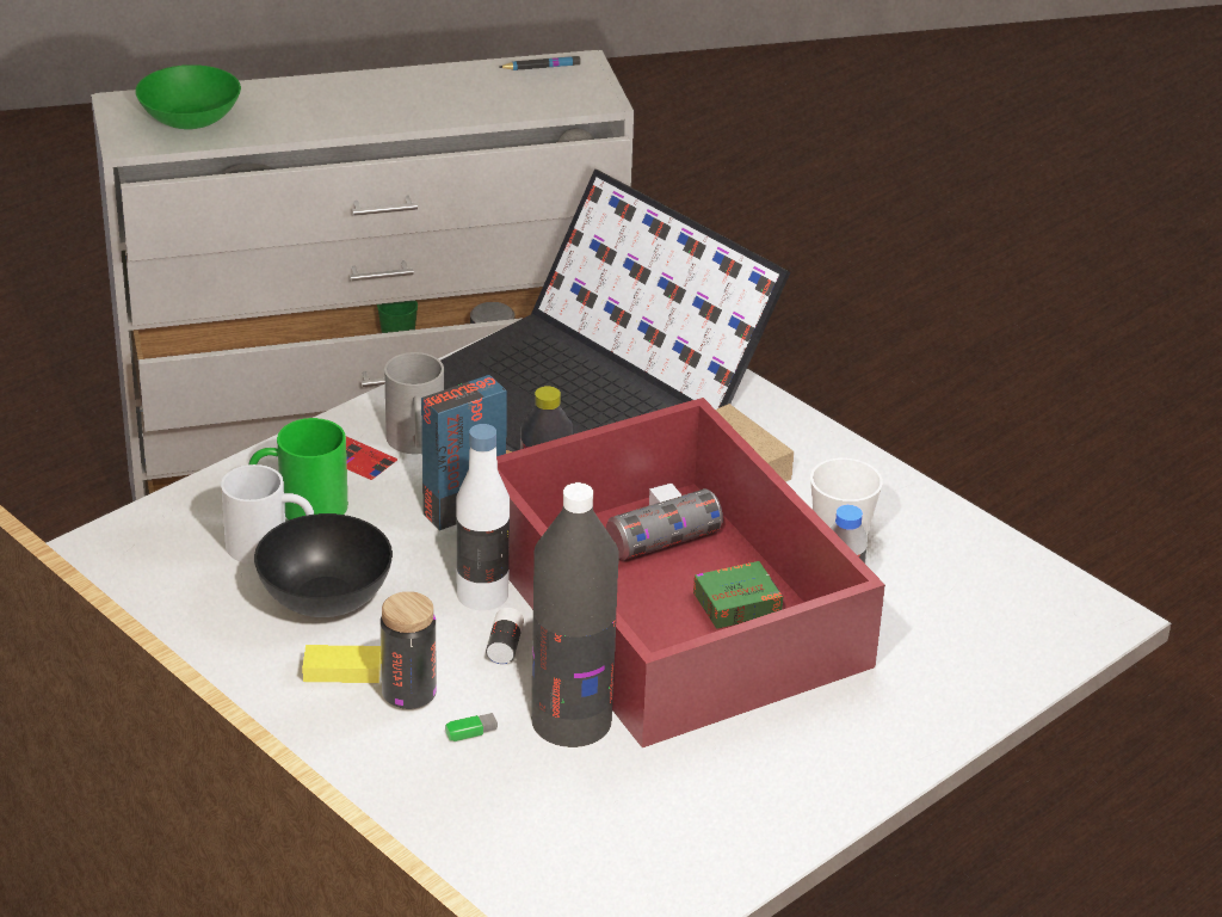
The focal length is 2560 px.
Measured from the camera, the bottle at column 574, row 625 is 2.66 m away.
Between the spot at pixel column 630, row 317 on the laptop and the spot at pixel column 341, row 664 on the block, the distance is 0.73 m.
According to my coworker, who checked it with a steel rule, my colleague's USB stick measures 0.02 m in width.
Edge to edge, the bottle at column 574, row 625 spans 0.08 m.
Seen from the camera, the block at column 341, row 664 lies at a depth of 2.83 m.
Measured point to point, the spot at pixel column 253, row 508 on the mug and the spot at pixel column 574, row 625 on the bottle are 0.49 m apart.
